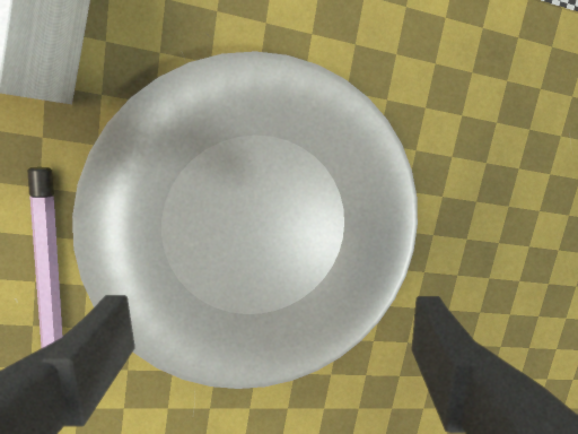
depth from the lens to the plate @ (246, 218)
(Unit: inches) 8.6 in
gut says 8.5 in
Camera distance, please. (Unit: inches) 8.6 in
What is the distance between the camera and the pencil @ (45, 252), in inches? 7.6 in
